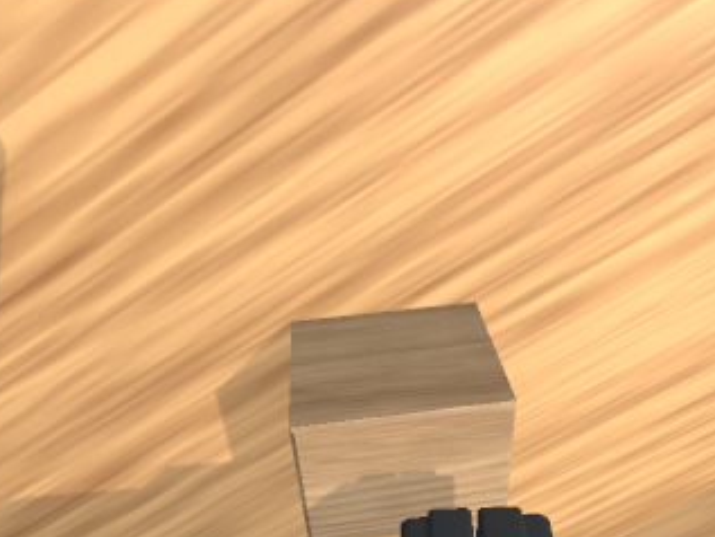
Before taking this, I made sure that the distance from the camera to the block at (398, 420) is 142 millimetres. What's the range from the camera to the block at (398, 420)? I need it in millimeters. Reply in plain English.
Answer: 142 millimetres.
